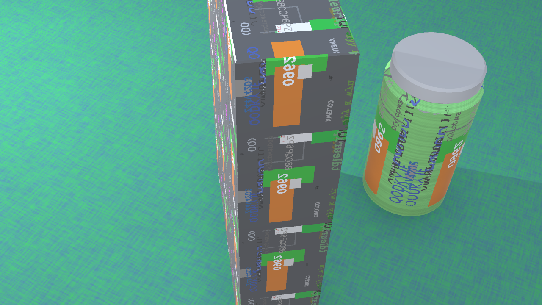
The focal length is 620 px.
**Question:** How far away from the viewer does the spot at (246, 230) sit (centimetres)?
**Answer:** Around 35.1 cm.

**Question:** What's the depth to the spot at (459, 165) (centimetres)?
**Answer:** Somewhere near 60.2 cm.

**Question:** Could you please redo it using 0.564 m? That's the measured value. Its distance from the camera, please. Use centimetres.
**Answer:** 56.4 cm from the camera.

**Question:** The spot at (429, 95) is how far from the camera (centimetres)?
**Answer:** The camera is 42.3 cm from the spot at (429, 95).

